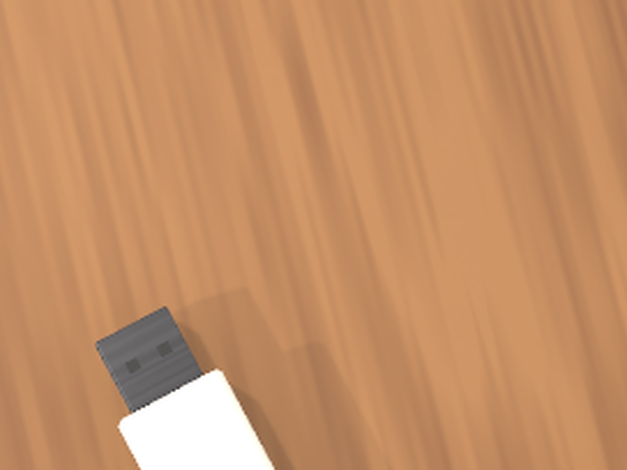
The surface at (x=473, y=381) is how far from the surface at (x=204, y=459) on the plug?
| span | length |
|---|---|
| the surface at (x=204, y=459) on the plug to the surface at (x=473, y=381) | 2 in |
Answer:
The direct distance between the surface at (x=204, y=459) on the plug and the surface at (x=473, y=381) works out to 2 in.
